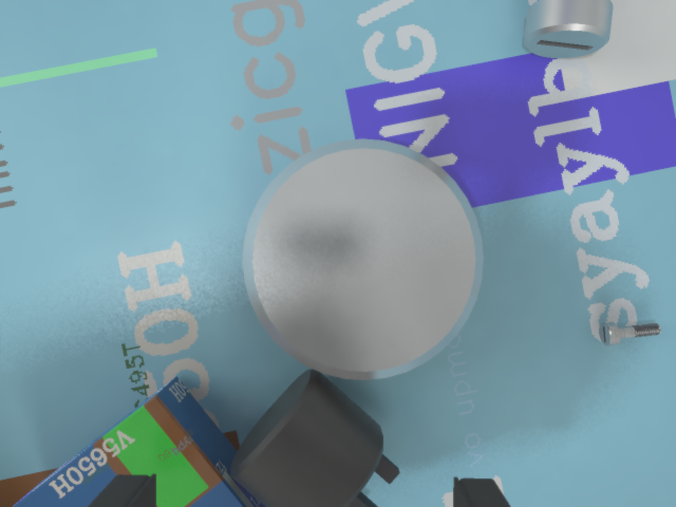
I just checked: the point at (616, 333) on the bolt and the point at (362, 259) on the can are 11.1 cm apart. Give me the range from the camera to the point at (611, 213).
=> 21.8 cm
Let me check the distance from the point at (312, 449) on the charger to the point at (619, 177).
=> 16.4 cm
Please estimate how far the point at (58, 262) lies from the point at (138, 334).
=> 4.3 cm
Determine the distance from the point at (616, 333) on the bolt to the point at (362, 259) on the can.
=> 11.1 cm
